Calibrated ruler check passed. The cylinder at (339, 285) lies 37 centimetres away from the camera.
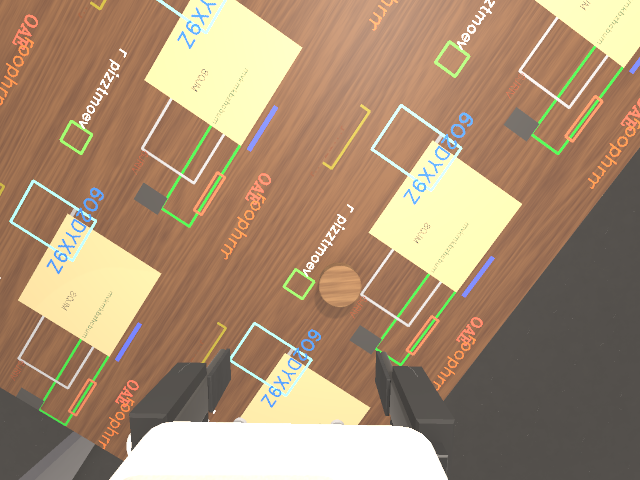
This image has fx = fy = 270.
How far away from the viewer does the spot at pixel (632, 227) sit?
101.9 centimetres.
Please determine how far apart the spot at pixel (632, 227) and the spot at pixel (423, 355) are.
122.8 centimetres.
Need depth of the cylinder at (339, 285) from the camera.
37 centimetres.
